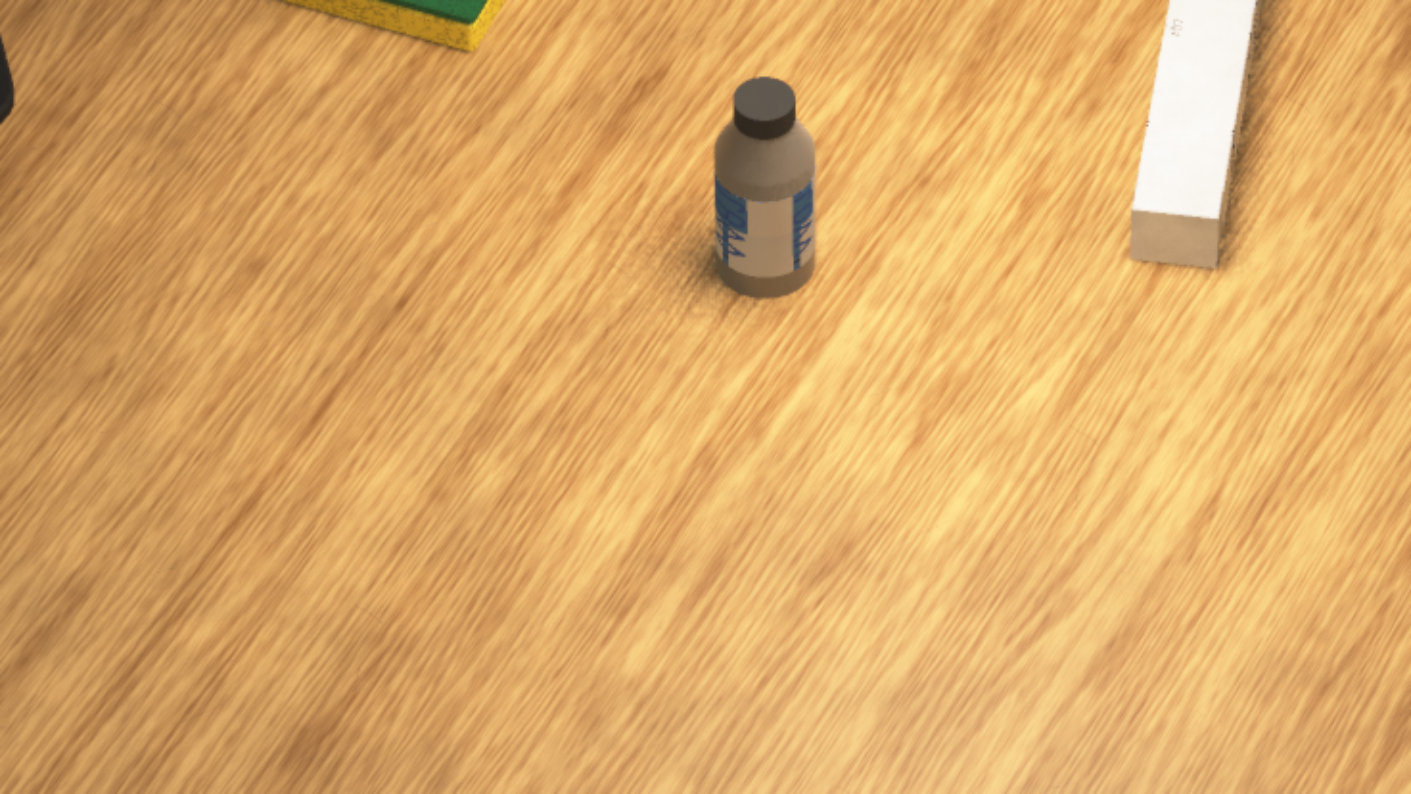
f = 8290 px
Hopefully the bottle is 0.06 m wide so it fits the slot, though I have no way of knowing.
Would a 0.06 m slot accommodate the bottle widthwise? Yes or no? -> Yes
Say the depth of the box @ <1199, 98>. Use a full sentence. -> The camera is separated from the box @ <1199, 98> by 4.09 m.
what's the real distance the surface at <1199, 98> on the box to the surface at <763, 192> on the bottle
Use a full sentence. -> The segment joining the surface at <1199, 98> on the box and the surface at <763, 192> on the bottle has a length of 0.24 m.
